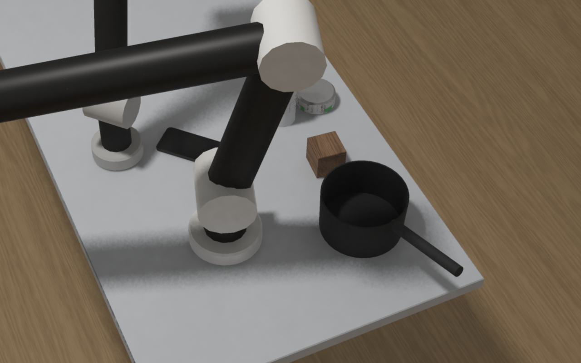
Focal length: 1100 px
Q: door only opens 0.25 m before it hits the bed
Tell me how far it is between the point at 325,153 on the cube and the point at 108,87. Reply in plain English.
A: Measured in 3D, the distance from the point at 325,153 on the cube to the point at 108,87 is 0.59 m.
